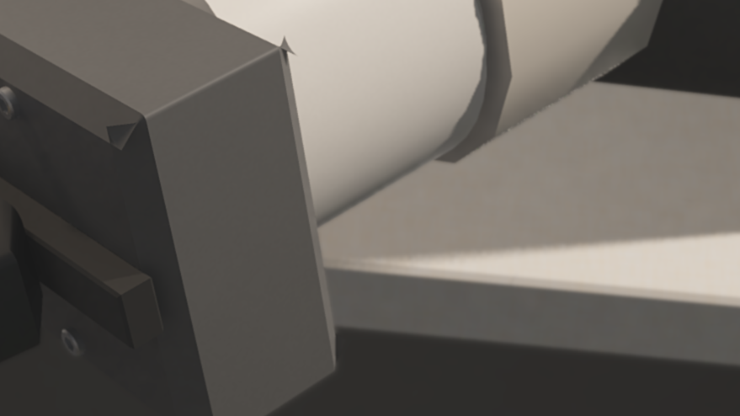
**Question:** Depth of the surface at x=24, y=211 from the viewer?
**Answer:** 27 cm from the camera.

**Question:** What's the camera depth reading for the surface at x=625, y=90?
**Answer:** Its depth is about 65 cm.

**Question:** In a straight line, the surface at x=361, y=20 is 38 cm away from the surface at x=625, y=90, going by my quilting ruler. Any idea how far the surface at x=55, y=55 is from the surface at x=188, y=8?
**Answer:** I get 2 cm.

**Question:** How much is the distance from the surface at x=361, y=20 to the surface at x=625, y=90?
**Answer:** It's 38 cm, as stated.

